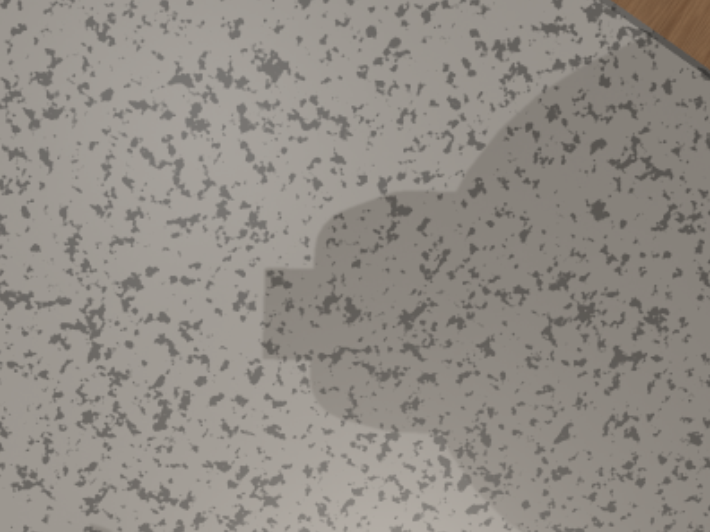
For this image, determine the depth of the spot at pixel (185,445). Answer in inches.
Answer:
Approximately 9.3 inches.
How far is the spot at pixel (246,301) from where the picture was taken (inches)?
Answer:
Approximately 9 inches.
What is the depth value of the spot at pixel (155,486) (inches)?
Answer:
Approximately 9.3 inches.
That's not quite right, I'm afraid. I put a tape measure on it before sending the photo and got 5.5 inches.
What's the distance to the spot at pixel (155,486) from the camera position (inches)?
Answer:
5.5 inches.
